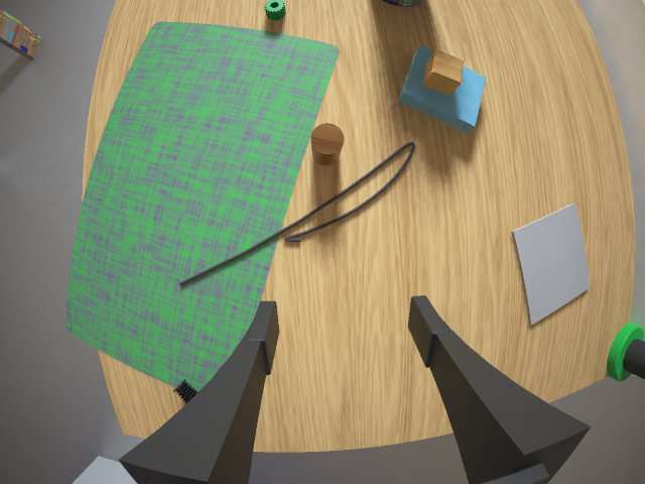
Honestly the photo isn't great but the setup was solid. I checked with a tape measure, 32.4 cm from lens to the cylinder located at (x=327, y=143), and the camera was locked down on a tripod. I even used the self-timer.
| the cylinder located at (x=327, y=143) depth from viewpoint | 32.4 cm |
